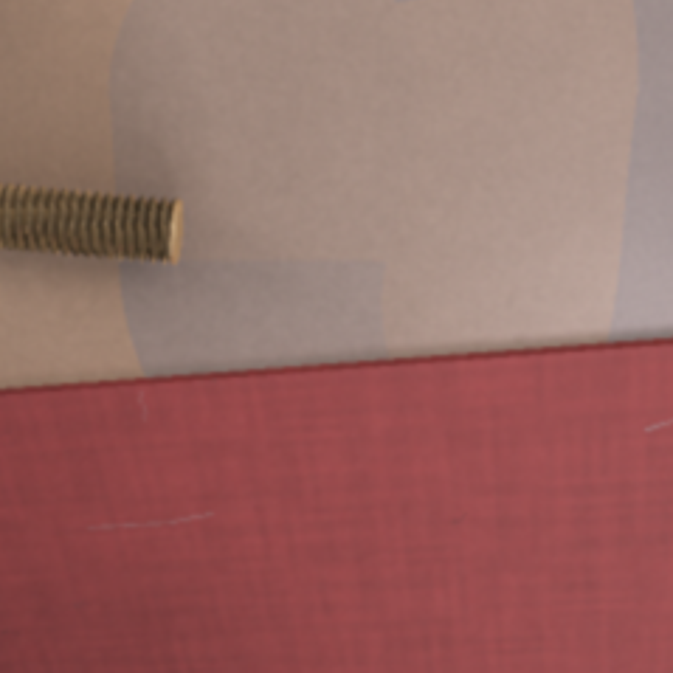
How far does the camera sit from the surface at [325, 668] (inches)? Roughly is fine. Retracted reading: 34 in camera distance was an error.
7 in
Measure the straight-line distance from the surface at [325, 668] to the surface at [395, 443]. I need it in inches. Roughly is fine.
2 in
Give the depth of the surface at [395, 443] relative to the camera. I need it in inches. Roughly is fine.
7 in
